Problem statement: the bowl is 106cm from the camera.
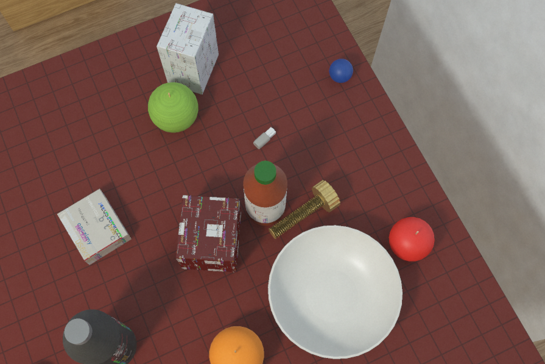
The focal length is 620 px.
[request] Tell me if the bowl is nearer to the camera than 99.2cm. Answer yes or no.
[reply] no
